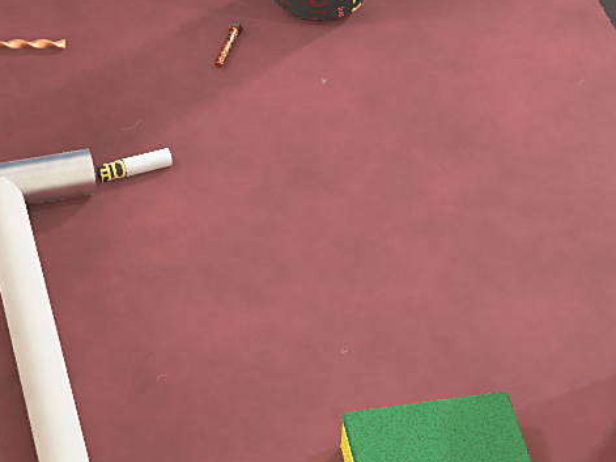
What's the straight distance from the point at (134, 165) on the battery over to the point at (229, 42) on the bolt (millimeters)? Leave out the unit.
129
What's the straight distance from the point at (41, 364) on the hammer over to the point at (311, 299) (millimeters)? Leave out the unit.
164
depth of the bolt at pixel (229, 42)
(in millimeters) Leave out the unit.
1253
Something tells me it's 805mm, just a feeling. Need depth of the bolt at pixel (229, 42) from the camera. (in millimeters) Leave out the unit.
1253
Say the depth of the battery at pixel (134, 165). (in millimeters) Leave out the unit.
1167
